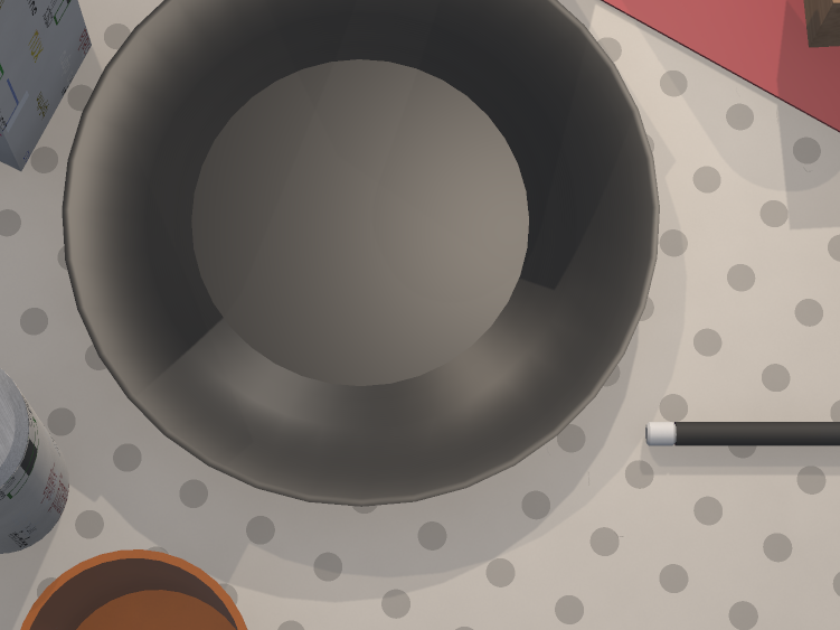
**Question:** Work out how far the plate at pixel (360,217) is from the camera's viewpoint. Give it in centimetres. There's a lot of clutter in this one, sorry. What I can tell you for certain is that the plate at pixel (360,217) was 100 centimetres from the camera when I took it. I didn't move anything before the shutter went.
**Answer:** 100 centimetres.

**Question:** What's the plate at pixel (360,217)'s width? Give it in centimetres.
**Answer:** 23.1 centimetres.

